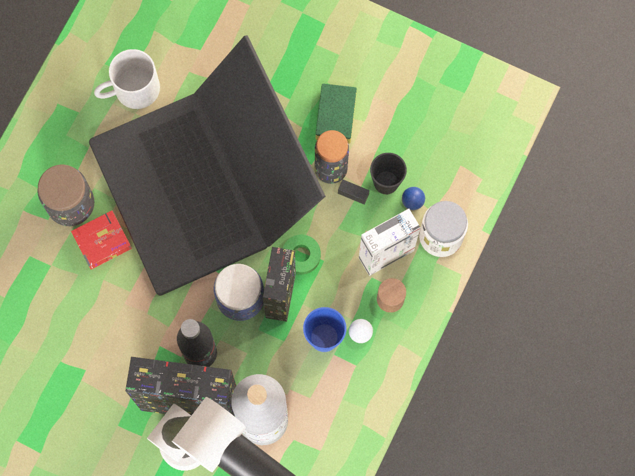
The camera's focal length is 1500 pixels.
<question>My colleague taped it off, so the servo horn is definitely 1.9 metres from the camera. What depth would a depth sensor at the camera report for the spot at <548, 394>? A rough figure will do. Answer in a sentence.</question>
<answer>I'd say 3.4 metres.</answer>
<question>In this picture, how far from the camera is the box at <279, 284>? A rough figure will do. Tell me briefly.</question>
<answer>Roughly 2.5 metres from the viewpoint.</answer>
